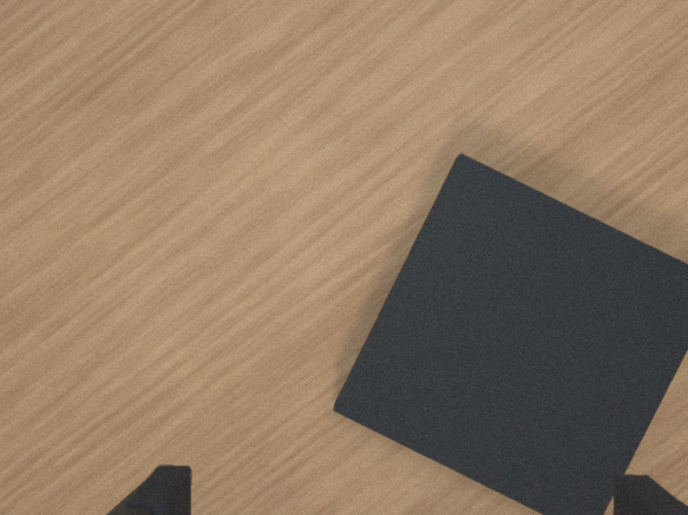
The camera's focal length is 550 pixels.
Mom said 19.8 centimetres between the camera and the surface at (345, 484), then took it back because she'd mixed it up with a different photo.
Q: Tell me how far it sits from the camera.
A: ~20.8 centimetres
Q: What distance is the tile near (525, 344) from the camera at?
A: ~19.6 centimetres
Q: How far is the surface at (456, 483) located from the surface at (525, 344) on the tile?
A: ~5.9 centimetres
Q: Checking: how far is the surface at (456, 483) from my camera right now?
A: ~20.7 centimetres
